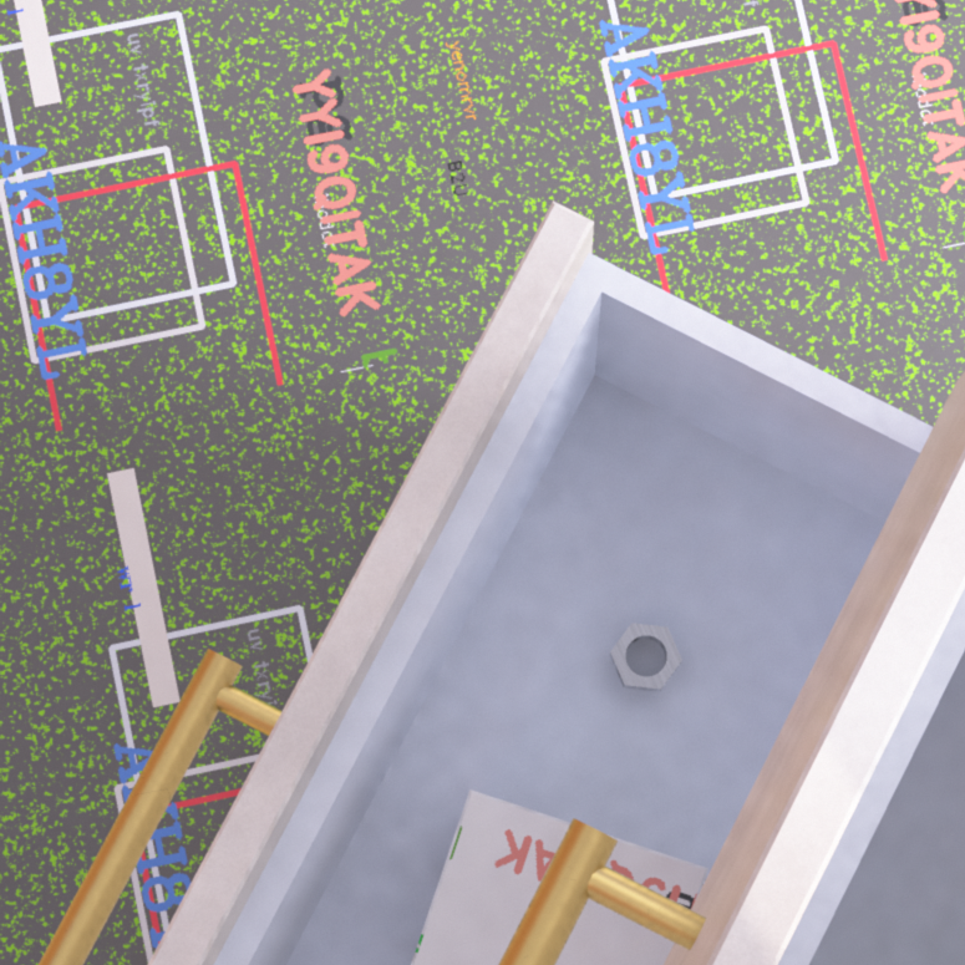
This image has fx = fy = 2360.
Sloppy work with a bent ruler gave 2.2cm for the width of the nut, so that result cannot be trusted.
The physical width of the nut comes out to 1.9cm.
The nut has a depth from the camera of 72.3cm.
